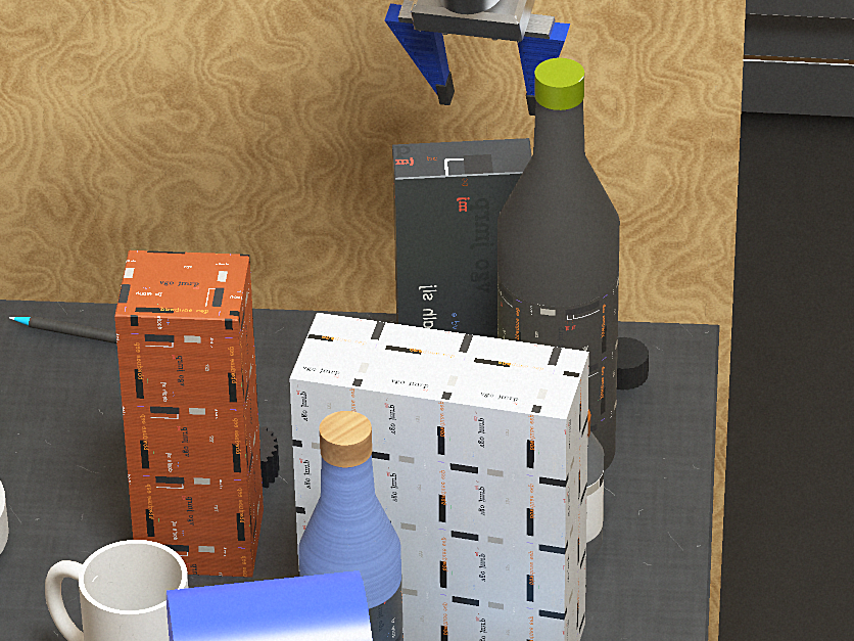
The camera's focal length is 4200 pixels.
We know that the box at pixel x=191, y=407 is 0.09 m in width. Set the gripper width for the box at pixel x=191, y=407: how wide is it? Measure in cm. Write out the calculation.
Physical size = 9.0 cm, as given
No estimate is needed, so the answer is 9.0 cm.
